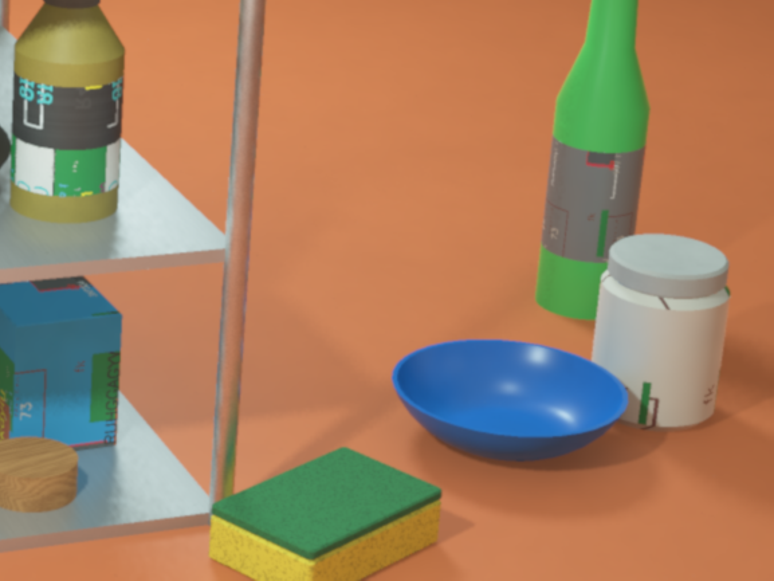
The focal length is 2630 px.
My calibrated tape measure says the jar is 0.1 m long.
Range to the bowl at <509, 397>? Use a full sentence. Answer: Measured from the camera, the bowl at <509, 397> is 1.34 m away.
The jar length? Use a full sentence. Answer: The true length of the jar, not its pixel size, is 0.1 m.
